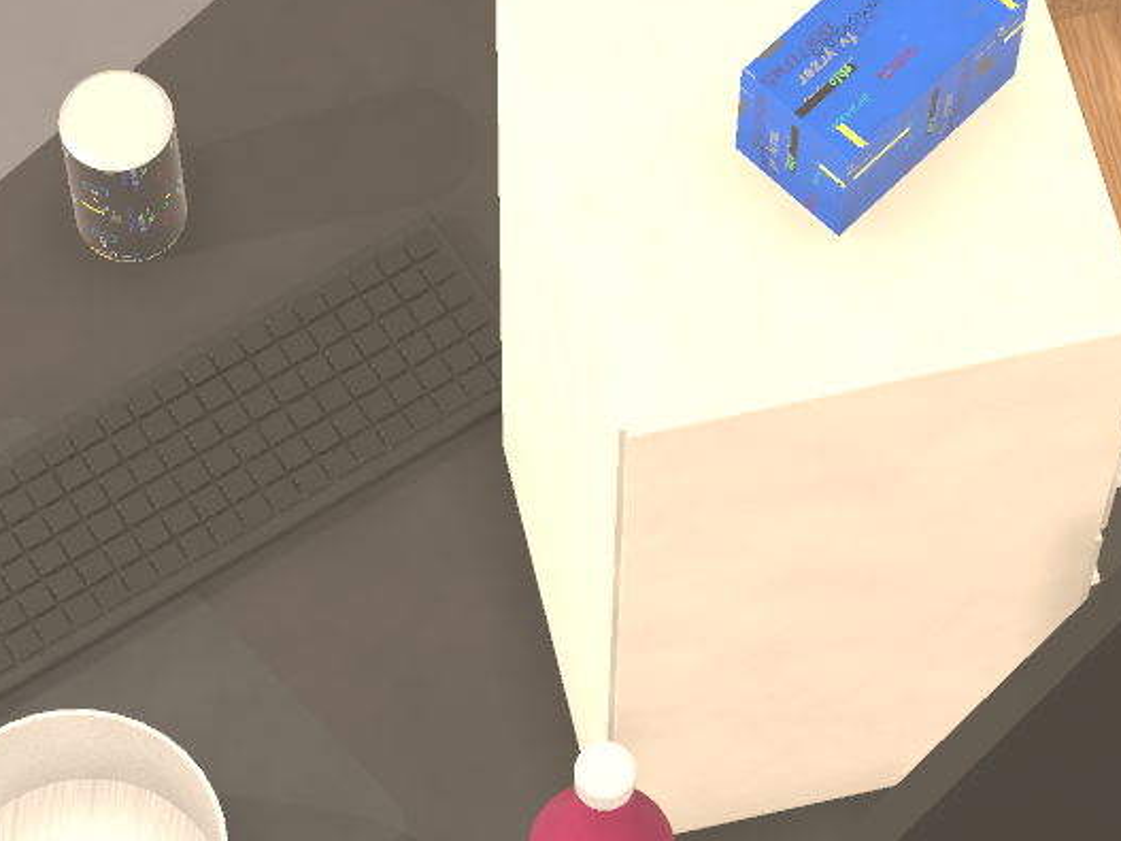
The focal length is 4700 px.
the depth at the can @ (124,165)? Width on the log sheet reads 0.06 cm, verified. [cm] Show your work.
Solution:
0.06 cm can't be right, so I'll go by the picture.
Actual span ≈ 6.4 cm
Edges: (68, 173), (179, 157)
Apparent span = √((179 − 68)² + (173 − 157)²) = 112 px
Distance from the camera = focal length × actual span / apparent span = 4700 × 6.4 / 112 = 268.6 cm
